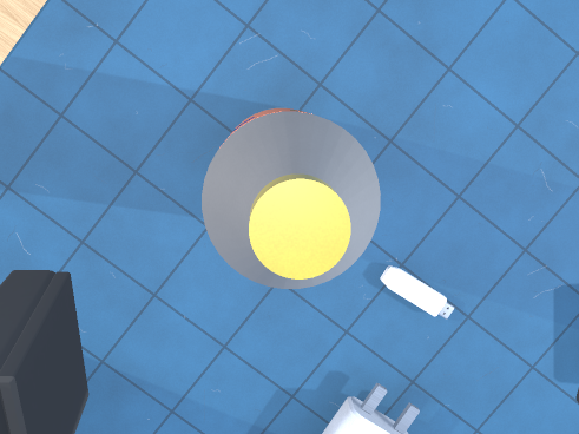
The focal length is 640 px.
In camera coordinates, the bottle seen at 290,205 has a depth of 186 millimeters.
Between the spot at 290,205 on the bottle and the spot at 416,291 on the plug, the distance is 190 millimeters.
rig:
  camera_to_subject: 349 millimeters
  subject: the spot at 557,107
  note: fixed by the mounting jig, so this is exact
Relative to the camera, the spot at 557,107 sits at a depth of 349 millimeters.
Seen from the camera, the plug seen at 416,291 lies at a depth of 357 millimeters.
